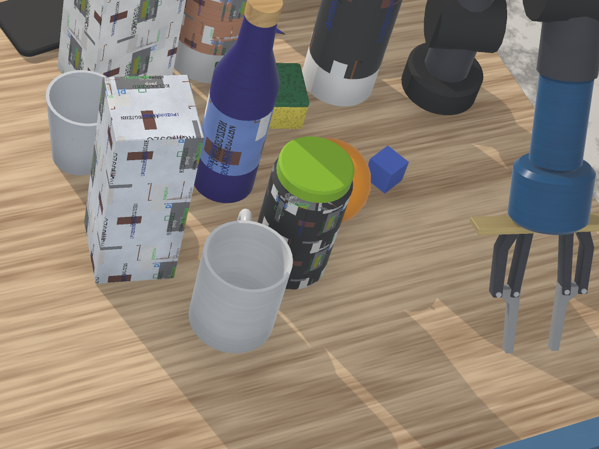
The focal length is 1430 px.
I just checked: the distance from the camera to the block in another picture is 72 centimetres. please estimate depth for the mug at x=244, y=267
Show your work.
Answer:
Physical size ≈ 11.6 cm
Edges: (218, 349), (258, 223)
Size in pixels = √((258 - 218)² + (349 - 223)²) = 132 px
Distance from the camera = focal length × physical size / size in pixels = 1430 × 11.6 / 132 = 125.7 cm
